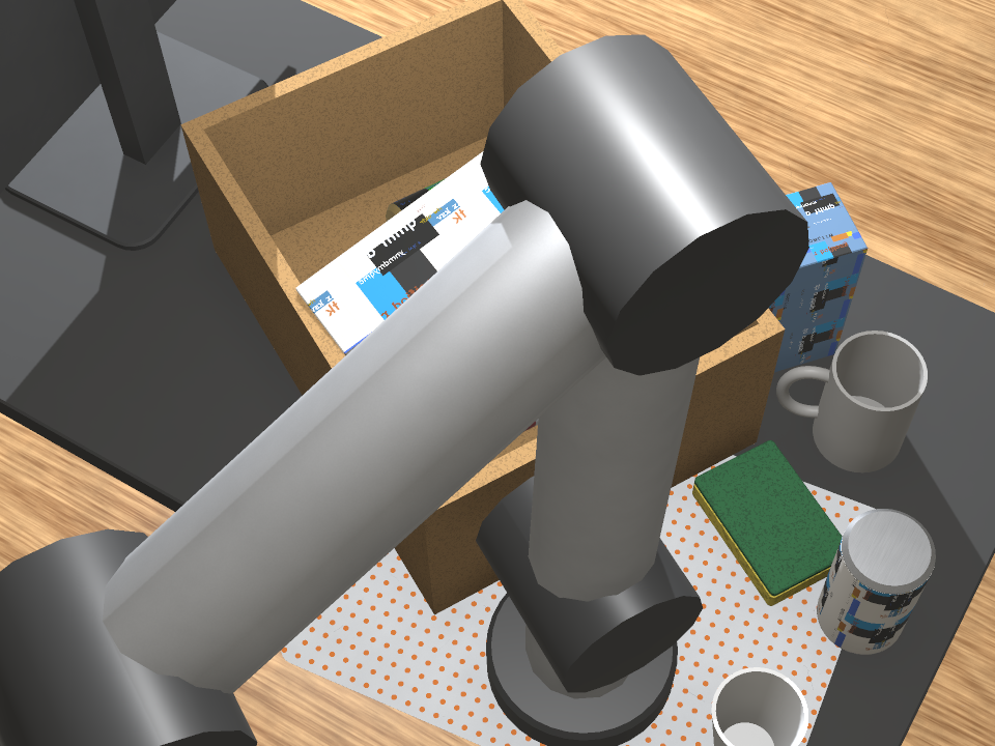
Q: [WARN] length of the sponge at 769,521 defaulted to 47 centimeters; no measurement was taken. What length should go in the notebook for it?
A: About 11.7 centimeters
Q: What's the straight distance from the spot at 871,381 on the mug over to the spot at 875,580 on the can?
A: About 24 centimeters
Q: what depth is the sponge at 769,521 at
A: About 128.5 centimeters
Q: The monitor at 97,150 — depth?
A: About 150.4 centimeters
